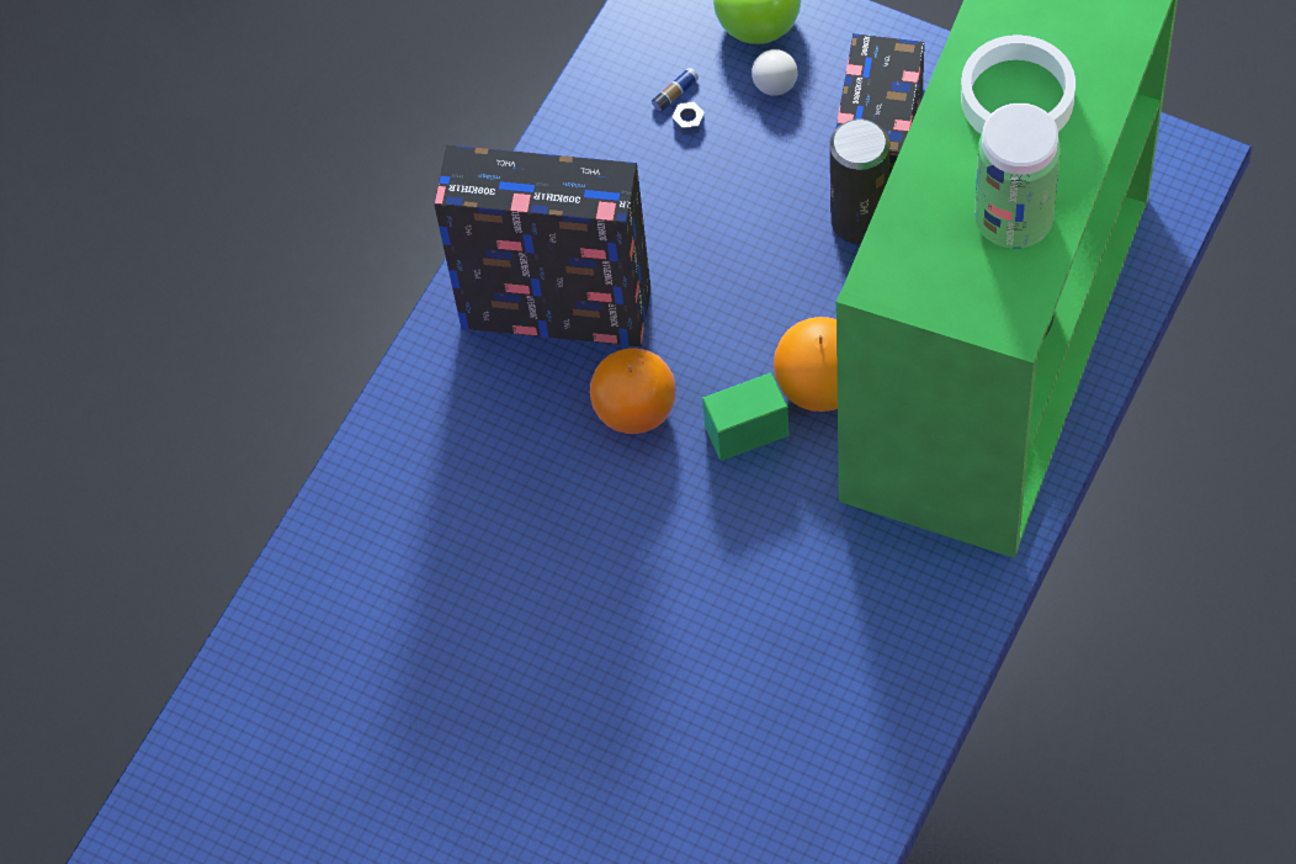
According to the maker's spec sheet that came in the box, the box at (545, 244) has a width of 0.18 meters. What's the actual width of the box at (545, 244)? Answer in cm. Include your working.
True size ≈ 18.0 cm (as stated)
So the width is 18.0 cm.
